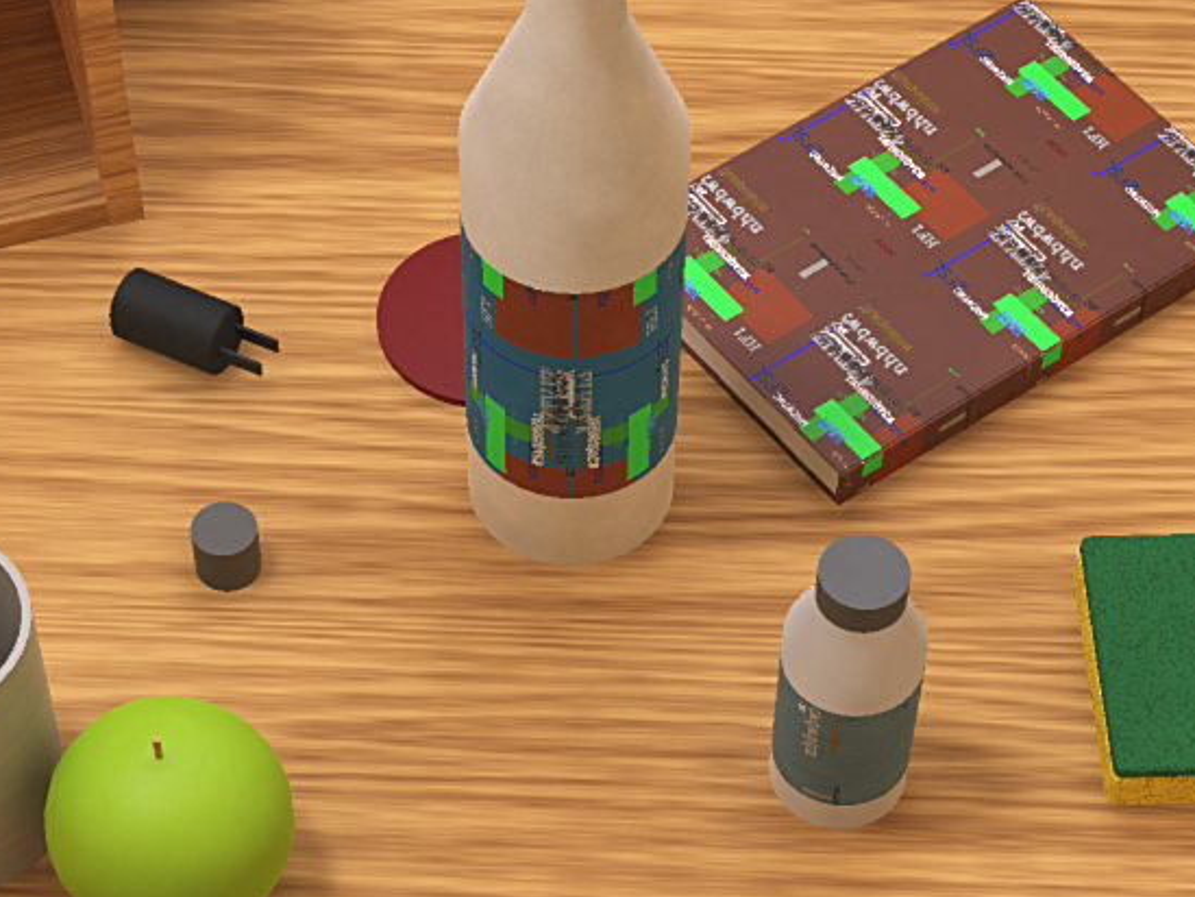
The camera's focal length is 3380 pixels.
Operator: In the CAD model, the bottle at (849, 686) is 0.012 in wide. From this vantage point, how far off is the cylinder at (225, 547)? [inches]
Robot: 47.6 in.
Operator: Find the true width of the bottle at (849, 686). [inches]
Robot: 0.012 in can't be right. It looks like about 1.8 in.
